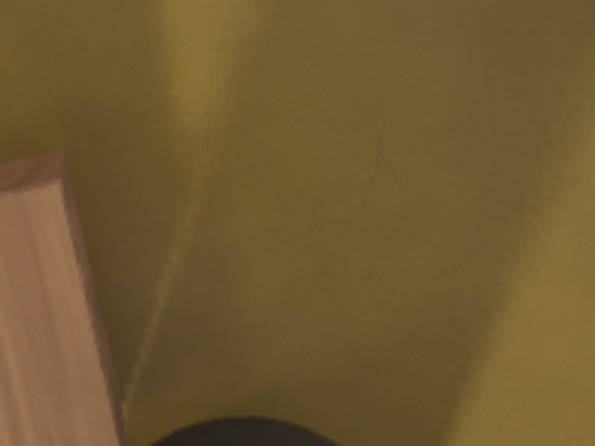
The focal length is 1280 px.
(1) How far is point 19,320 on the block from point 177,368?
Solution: 1.7 in
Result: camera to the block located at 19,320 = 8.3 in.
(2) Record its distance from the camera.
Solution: 8.3 in
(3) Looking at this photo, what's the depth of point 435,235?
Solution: 9.7 in
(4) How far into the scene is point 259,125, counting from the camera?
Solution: 9.3 in
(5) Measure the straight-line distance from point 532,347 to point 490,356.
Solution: 0.3 in
